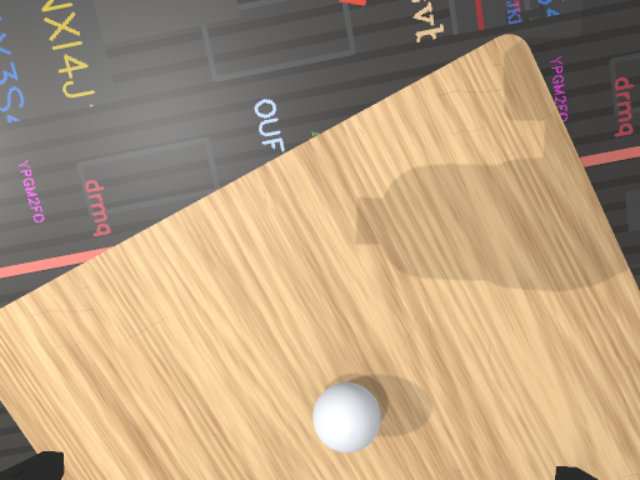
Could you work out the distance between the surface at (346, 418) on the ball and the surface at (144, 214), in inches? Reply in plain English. In the real scene, the surface at (346, 418) on the ball and the surface at (144, 214) are separated by 6.9 inches, point to point.
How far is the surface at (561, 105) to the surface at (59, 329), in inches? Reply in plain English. The straight-line distance between the surface at (561, 105) and the surface at (59, 329) is 13.6 inches.
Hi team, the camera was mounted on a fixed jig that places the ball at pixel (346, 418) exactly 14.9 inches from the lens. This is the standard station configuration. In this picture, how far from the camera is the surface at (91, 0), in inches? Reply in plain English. The distance from the camera to the surface at (91, 0) is 14.5 inches.
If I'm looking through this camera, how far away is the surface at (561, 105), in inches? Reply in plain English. The z-distance from the camera to the surface at (561, 105) is 15.1 inches.
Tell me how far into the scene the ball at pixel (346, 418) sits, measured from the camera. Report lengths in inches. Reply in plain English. Seen from the camera, the ball at pixel (346, 418) lies at a depth of 14.9 inches.
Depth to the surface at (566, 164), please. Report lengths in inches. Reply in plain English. In camera coordinates, the surface at (566, 164) has a depth of 15.4 inches.
